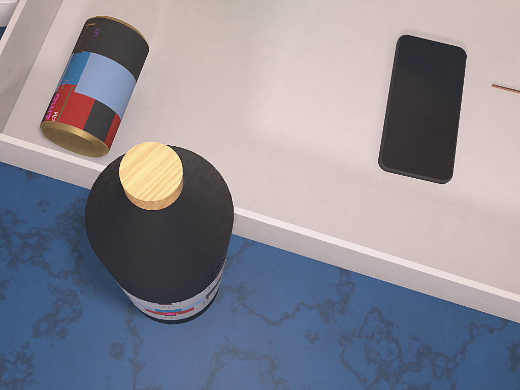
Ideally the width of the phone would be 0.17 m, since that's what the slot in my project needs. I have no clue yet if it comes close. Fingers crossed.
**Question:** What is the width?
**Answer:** Width-wise, the phone comes in at 0.078 m.

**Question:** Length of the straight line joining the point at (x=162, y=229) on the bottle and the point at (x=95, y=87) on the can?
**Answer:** The distance from the point at (x=162, y=229) on the bottle to the point at (x=95, y=87) on the can is 0.288 m.

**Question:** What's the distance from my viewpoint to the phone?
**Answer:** The phone sits 0.661 m from the camera.

